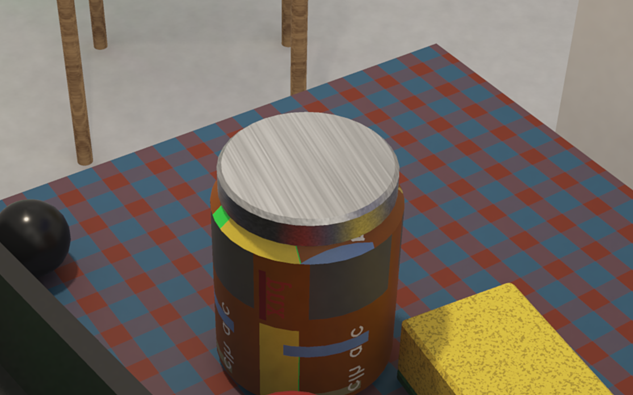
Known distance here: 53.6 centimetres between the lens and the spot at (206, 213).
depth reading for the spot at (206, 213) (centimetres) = 53.6
